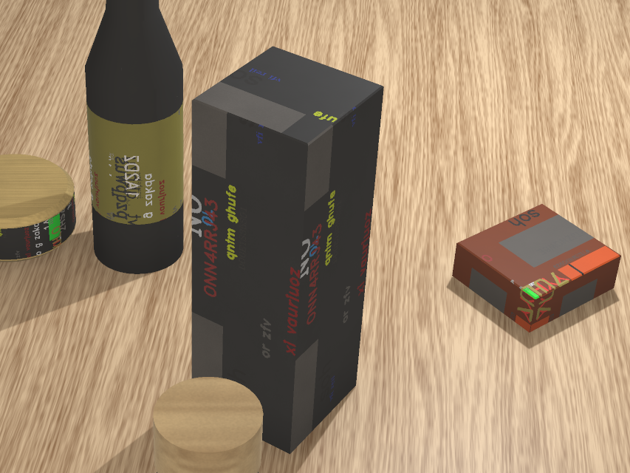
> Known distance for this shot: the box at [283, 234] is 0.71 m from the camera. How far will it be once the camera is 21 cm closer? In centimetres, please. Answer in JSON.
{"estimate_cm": 50}
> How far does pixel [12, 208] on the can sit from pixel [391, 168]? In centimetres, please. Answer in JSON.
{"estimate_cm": 28.4}
